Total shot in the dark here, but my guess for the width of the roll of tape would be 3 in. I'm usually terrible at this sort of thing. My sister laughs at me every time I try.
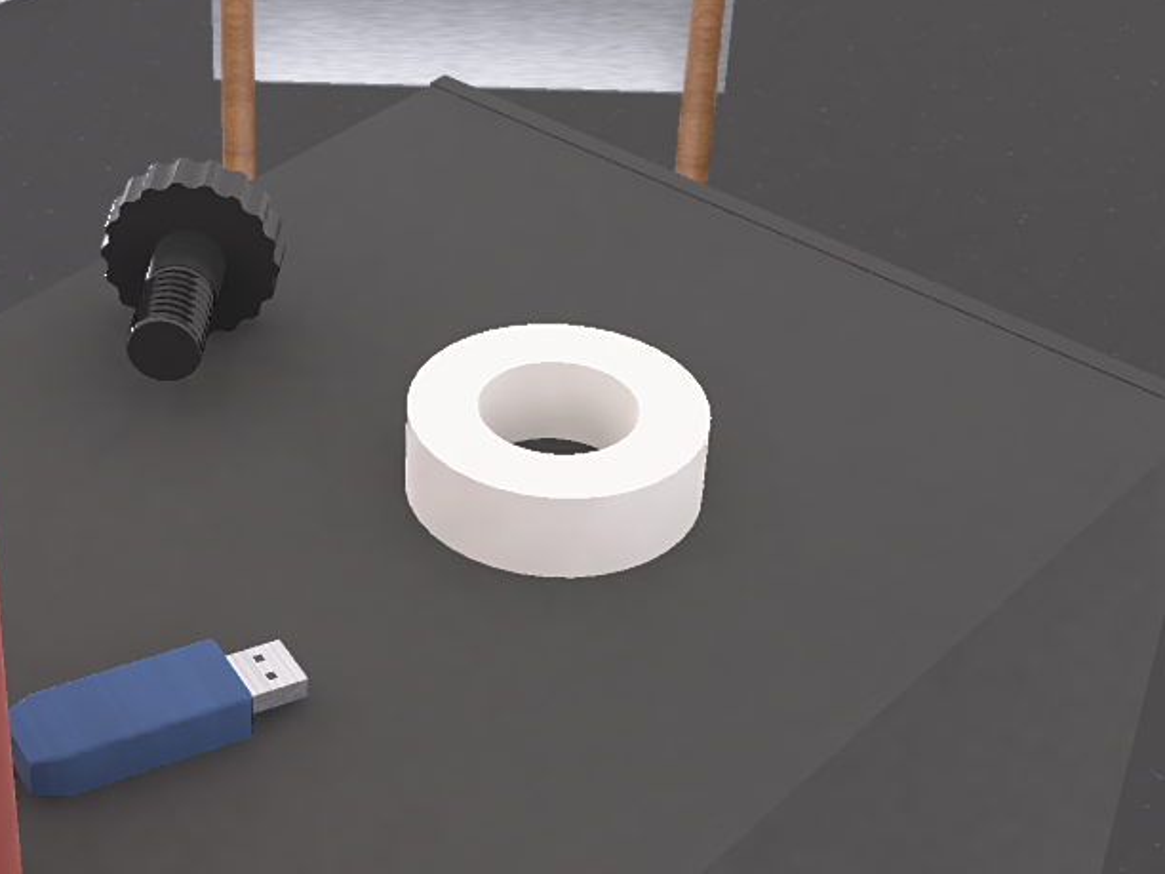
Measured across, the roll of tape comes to 2.3 in.
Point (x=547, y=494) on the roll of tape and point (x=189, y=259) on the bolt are 3.9 in apart.
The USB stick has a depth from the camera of 17.8 in.
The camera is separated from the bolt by 21.4 in.
